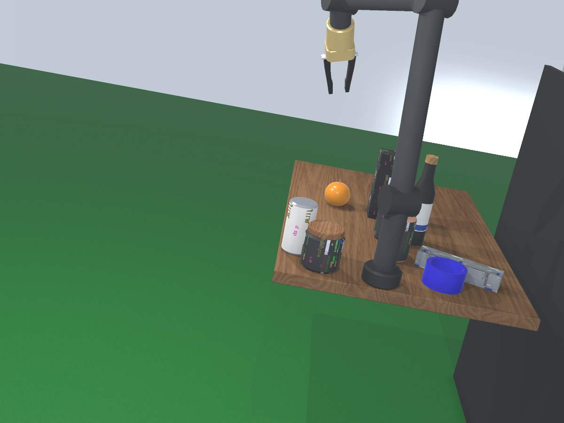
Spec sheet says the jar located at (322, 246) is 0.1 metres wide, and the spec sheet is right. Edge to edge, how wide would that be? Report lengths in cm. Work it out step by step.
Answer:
Physical size ≈ 10.0 cm (from the question)
No estimate is needed, so the answer is 10.0 cm.
